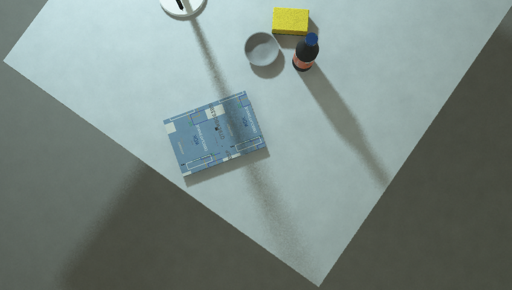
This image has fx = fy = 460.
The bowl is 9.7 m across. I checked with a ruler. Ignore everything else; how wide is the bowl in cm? It looks closer to 9.7 cm, so I'd double-check that 9.7 m.
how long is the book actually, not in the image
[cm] about 24.8 cm
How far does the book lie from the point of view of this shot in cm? about 130.7 cm
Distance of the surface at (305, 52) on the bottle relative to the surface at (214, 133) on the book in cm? about 34.5 cm
